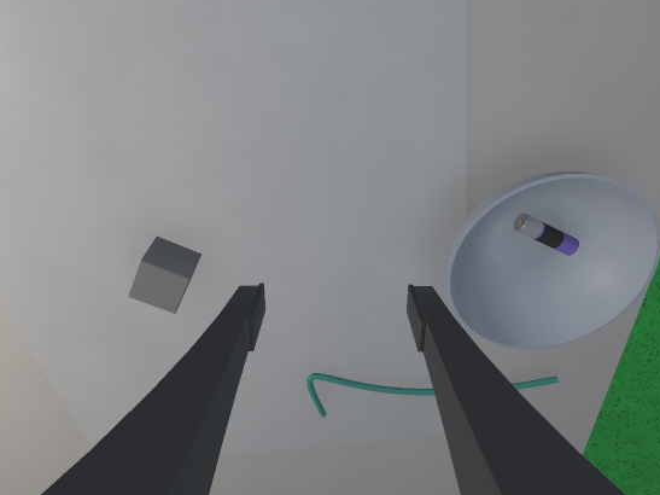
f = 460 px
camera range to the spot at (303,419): 47 cm
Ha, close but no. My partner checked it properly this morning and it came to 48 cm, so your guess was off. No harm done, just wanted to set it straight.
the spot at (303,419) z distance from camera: 48 cm
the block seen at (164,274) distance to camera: 34 cm
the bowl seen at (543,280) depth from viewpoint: 38 cm
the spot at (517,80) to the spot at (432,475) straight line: 44 cm
